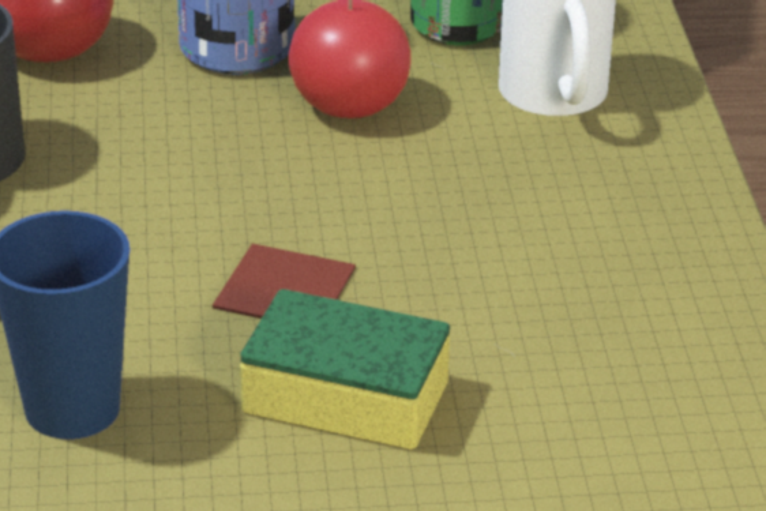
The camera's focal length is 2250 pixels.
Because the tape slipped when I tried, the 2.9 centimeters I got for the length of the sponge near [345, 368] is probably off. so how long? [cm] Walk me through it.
Distance from the camera ~ 111.2 cm
Edges: (246, 346), (443, 389)
Apparent size = sqrt((443 - 246)**2 + (389 - 346)**2) = 202 px
True size = distance from the camera * apparent size / focal length = 111.2 * 202 / 2250 = 10.0 cm
